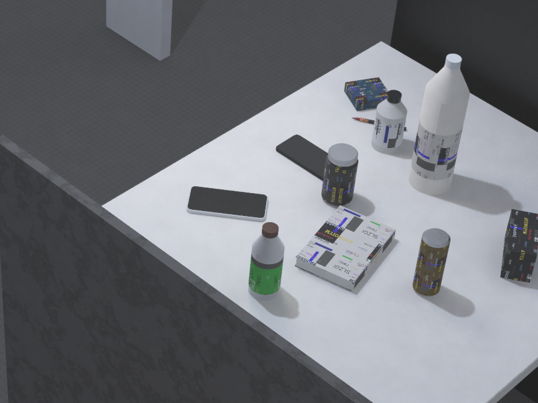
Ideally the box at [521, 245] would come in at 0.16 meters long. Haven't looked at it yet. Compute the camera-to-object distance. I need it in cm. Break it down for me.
Physical span ≈ 14.0 cm
Edge pixels: (516, 279), (524, 211)
Span in the image = sqrt((524 - 516)^2 + (279 - 211)^2) = 68 px
Focal length ≈ 1510 px
Depth = focal length * physical span / span in the image = 1510 * 14.0 / 68 = 310.9 cm
